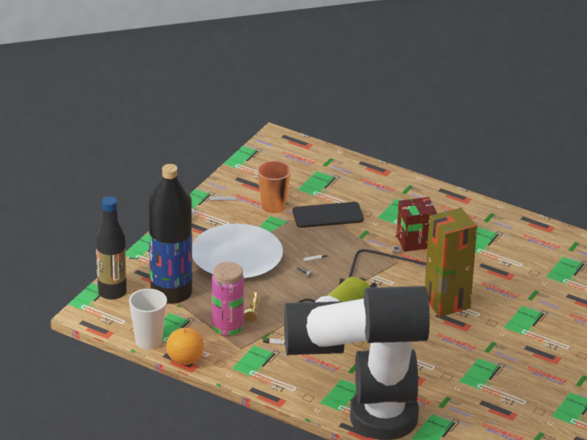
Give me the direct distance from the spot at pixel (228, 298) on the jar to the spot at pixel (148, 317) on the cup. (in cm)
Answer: ~17 centimeters.
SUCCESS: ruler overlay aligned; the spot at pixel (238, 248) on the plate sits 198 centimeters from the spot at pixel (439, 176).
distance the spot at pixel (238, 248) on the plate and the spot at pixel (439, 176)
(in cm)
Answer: 198 centimeters.
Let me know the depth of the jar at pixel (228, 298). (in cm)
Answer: ~460 centimeters.
